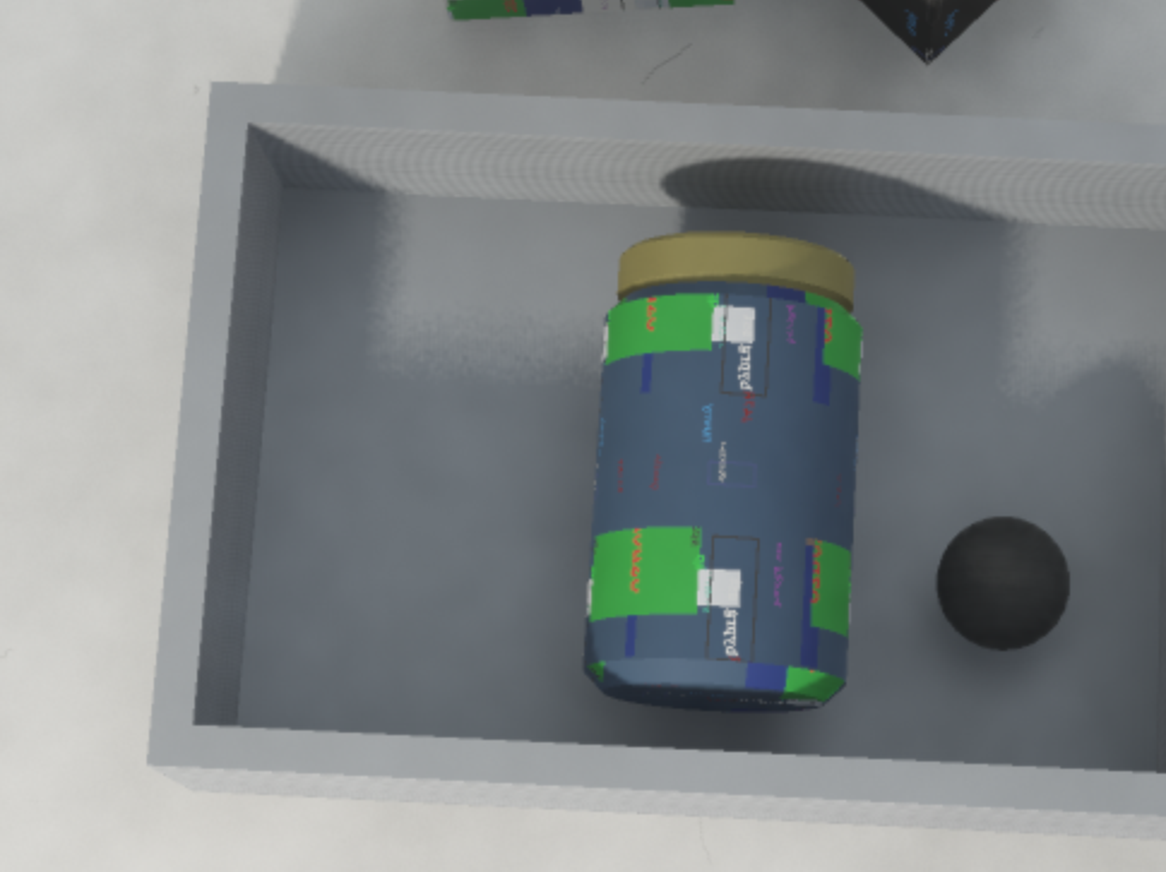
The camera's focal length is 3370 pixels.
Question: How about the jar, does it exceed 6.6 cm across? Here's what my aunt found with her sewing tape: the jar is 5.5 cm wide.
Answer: No.

